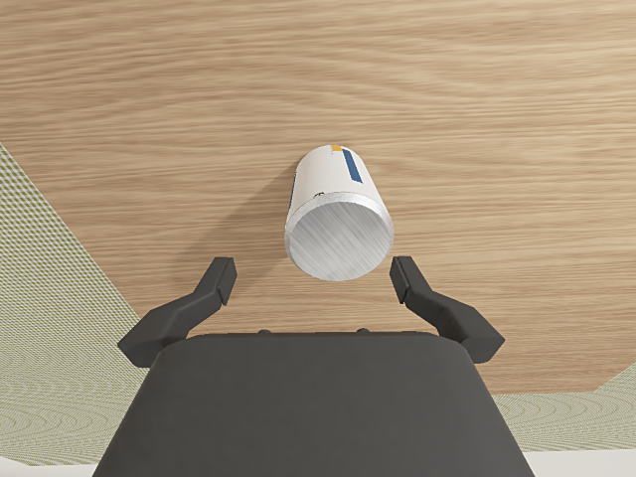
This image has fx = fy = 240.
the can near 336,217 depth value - 15 cm.
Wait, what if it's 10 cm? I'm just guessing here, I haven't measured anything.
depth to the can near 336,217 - 15 cm.
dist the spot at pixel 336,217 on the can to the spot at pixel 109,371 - 266 cm.
